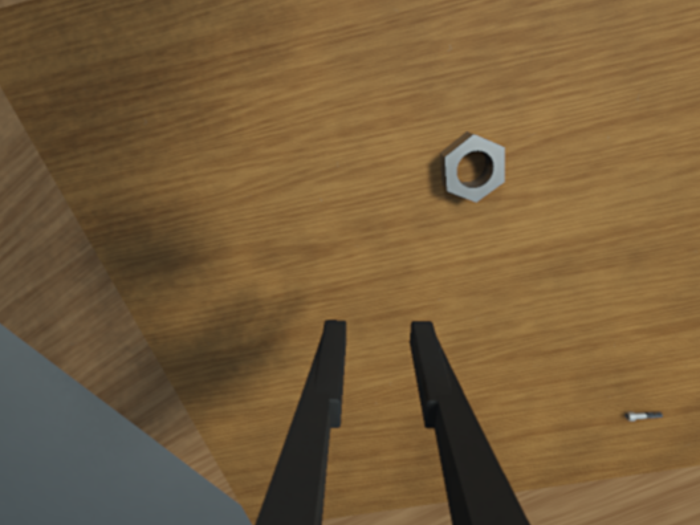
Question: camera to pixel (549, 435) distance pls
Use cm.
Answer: 32.1 centimetres.

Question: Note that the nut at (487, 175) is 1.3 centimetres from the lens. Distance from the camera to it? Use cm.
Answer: Roughly 22.5 centimetres. The 1.3 centimetres figure must have the wrong number or unit.

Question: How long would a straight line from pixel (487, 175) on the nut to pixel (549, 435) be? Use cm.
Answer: 23.9 centimetres.

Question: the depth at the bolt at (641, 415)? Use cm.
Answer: 30.2 centimetres.

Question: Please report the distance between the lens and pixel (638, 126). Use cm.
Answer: 22.1 centimetres.

